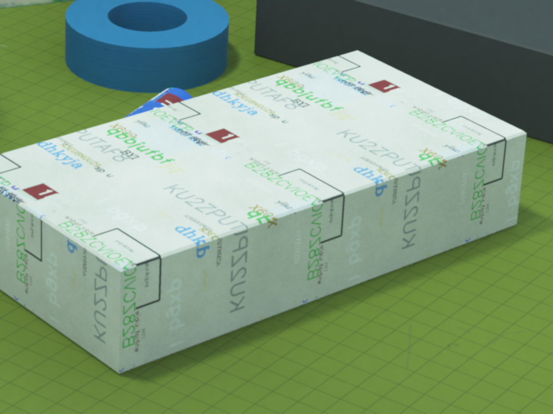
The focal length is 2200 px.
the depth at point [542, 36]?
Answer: Point [542, 36] sits about 837 millimeters away.
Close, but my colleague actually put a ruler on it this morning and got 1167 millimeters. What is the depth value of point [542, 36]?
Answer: 1167 millimeters, going by the figure you gave.
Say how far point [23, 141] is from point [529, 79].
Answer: It comes to 267 millimeters.
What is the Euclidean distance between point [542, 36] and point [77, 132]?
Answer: It comes to 277 millimeters.
